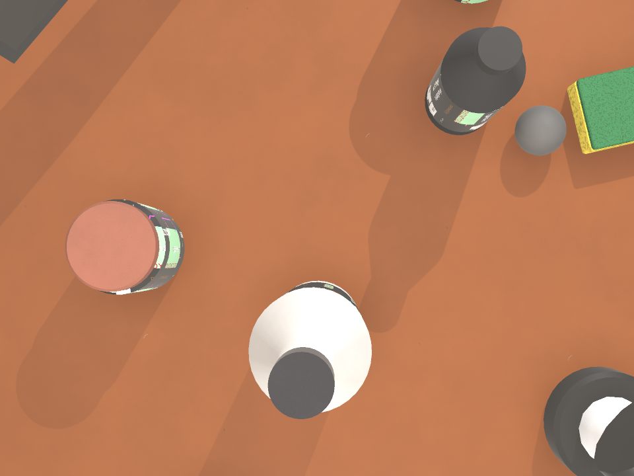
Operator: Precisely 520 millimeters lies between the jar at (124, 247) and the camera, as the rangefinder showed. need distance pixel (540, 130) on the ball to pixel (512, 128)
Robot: 45 millimeters
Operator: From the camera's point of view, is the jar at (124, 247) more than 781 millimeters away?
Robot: no
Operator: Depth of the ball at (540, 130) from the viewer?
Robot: 568 millimeters
